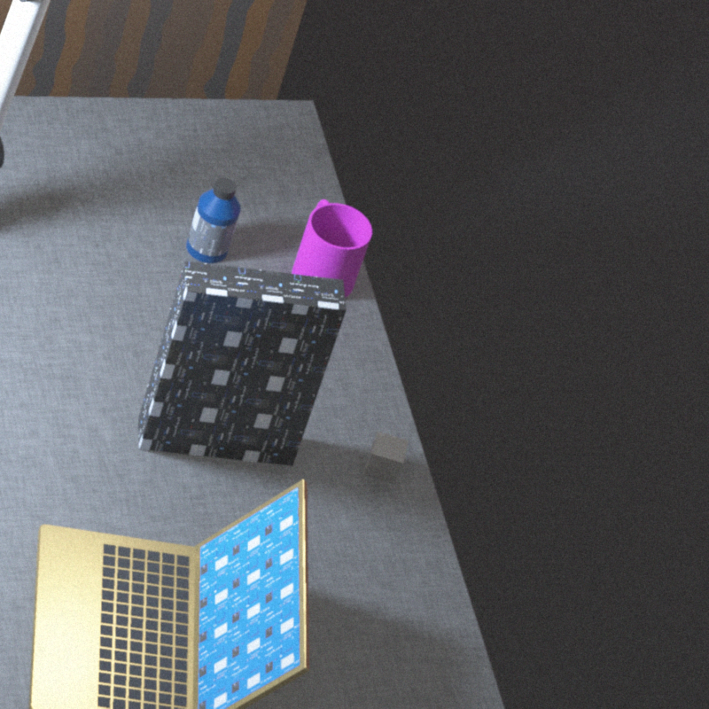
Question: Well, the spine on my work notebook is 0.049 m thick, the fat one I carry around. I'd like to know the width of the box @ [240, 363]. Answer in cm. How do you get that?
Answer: Depth ≈ 489.3 cm
Edge pixels: (161, 340), (319, 387)
Apparent size = √((319 - 161)² + (387 - 340)²) = 165 px
Focal length ≈ 3830 px
Physical size = depth × apparent size / focal length = 489.3 × 165 / 3830 = 21.1 cm
